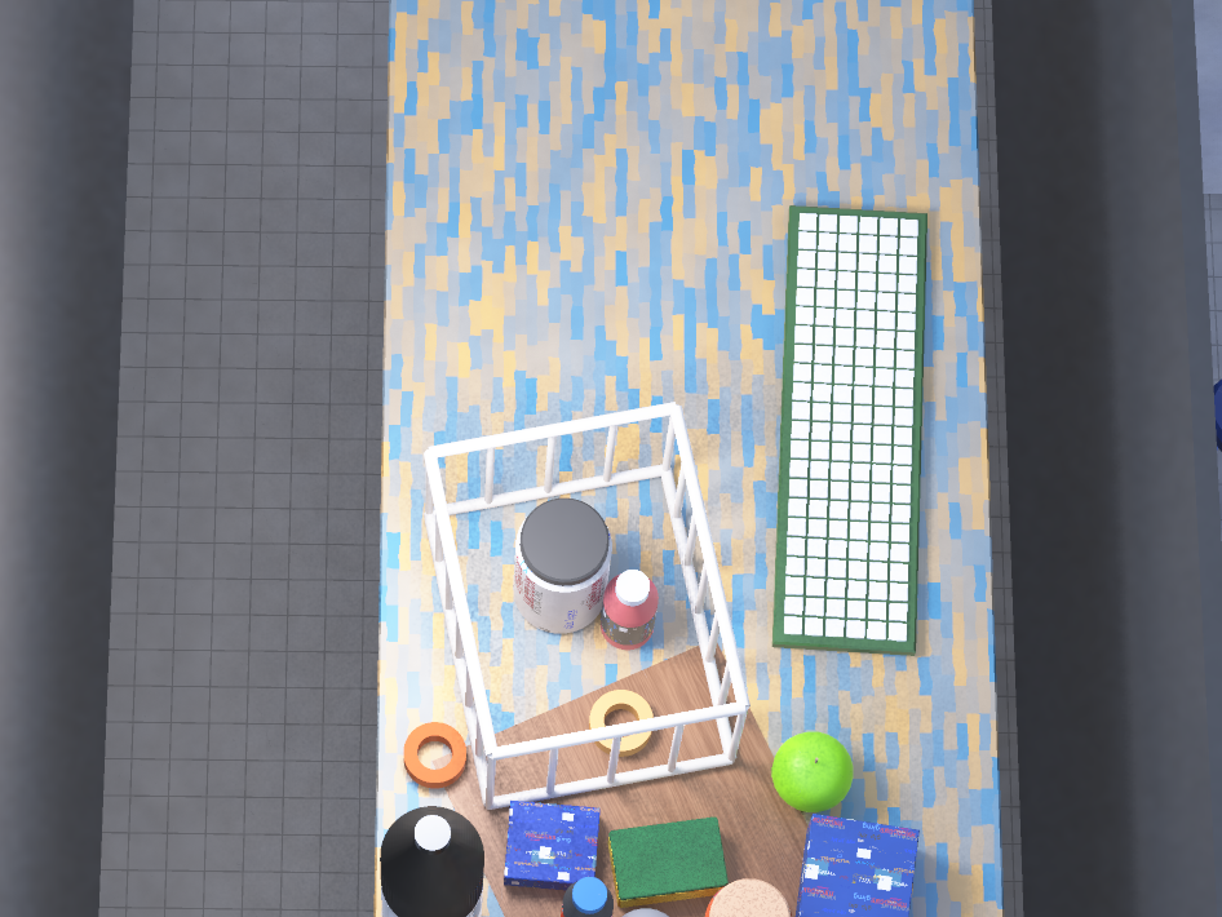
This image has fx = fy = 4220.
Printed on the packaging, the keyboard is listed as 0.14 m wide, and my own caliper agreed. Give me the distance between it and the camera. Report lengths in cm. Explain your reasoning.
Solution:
Real span ≈ 14.0 cm (given)
Endpoints: (780, 427), (921, 433)
Span in pixels = sqrt((921 - 780)^2 + (433 - 427)^2) = 141 px
Distance from the camera = focal length * real span / span in pixels = 4220 * 14.0 / 141 = 419.0 cm
